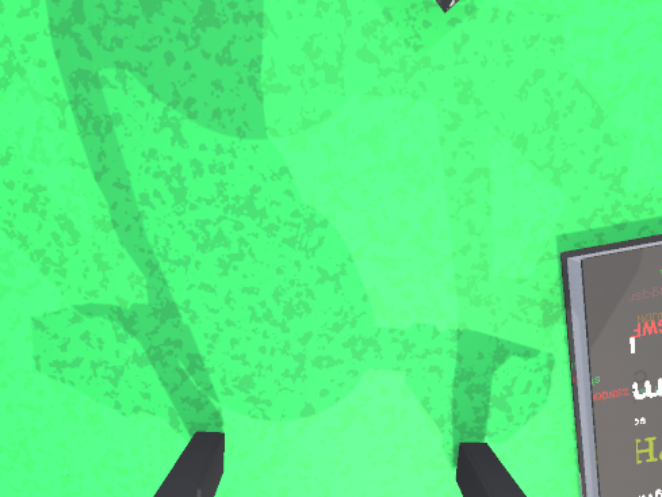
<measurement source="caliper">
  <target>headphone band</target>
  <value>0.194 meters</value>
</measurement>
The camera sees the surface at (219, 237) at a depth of 0.133 meters.
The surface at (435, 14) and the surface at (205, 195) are 0.087 meters apart.
